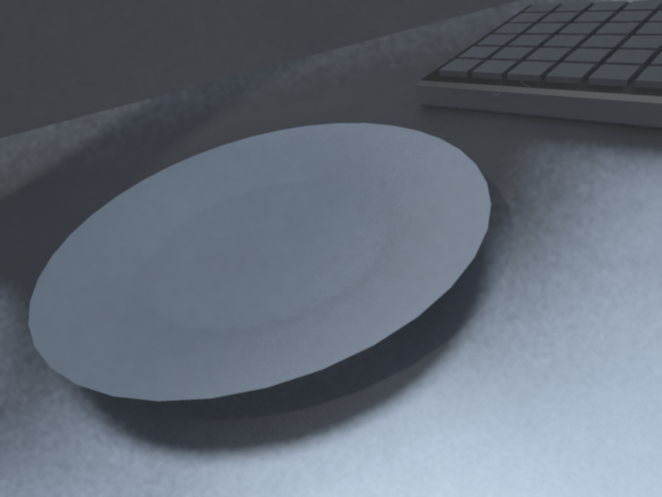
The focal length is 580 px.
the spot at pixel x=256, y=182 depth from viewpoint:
10.4 inches
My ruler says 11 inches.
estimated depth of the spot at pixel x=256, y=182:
11 inches
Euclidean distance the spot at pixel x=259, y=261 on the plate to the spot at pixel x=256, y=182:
2.6 inches
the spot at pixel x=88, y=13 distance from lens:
22.5 inches
